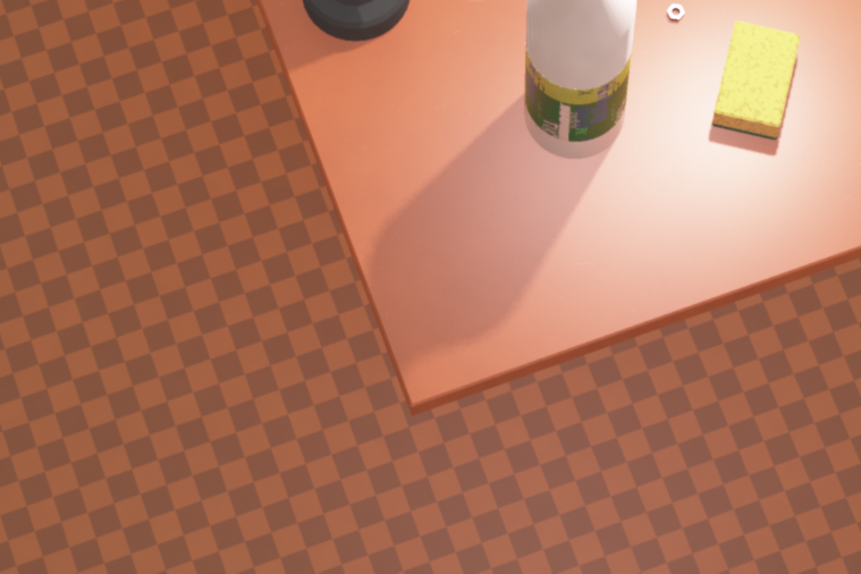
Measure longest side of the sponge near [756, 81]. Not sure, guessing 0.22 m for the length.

0.1 m

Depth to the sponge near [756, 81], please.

2.7 m

